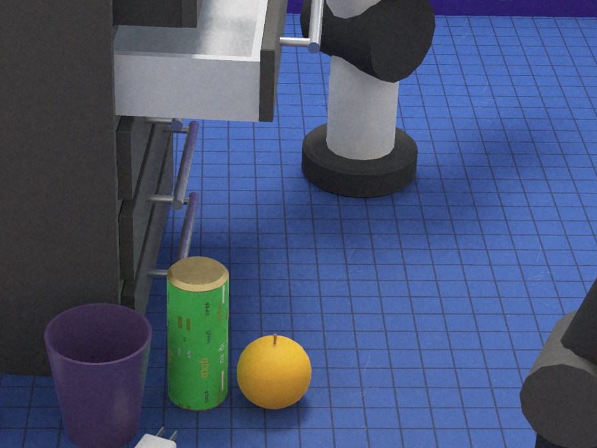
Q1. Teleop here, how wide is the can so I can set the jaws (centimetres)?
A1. approx. 5 centimeters

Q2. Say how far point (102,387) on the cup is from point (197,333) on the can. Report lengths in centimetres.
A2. approx. 10 centimeters

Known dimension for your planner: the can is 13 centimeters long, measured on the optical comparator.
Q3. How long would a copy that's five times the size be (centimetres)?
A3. 65 centimeters

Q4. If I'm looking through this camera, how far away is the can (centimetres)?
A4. approx. 128 centimeters

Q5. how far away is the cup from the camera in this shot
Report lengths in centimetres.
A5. approx. 123 centimeters

